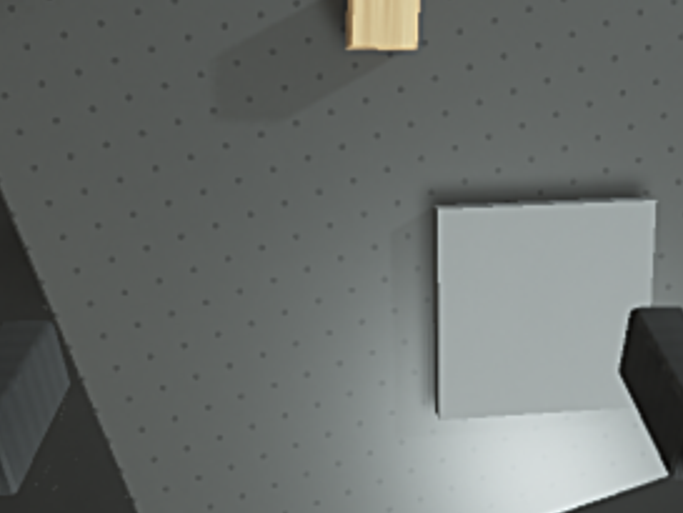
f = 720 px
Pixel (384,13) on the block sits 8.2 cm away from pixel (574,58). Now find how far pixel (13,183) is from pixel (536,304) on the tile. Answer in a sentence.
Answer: Measured in 3D, the distance from pixel (536,304) on the tile to pixel (13,183) is 20.6 cm.
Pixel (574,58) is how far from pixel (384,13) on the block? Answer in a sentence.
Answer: As the crow flies, pixel (384,13) on the block to pixel (574,58) is 8.2 cm.
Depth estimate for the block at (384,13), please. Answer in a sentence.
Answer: The distance between the lens and the block at (384,13) is 24 cm.
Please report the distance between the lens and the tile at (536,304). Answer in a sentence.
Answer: In camera coordinates, the tile at (536,304) has a depth of 28.6 cm.
